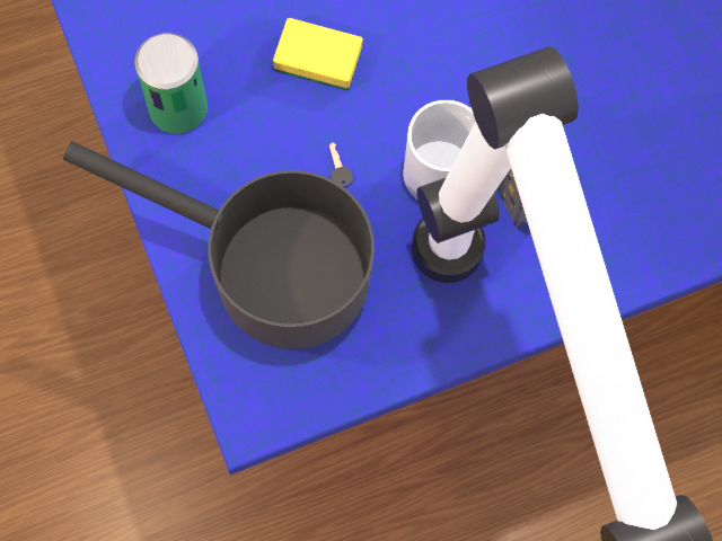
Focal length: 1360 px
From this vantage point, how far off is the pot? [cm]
149

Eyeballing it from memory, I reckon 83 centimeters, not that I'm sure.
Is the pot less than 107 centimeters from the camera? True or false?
False.

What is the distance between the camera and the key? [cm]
152

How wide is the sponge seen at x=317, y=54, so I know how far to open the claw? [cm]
6

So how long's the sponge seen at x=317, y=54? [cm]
9

